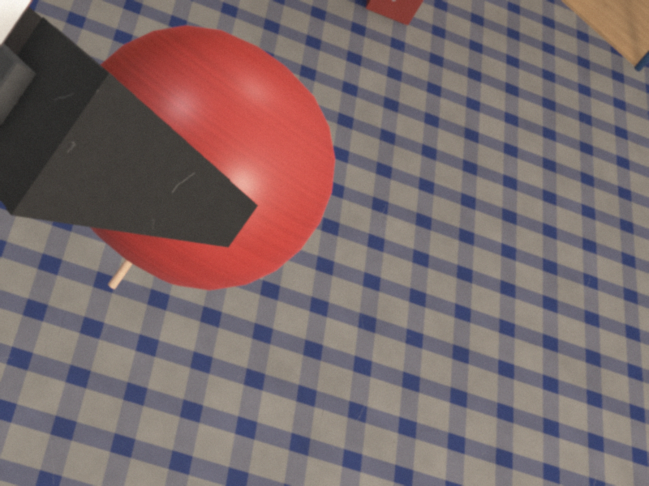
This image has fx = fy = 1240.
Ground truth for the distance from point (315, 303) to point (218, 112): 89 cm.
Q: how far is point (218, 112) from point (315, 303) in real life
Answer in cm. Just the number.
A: 89
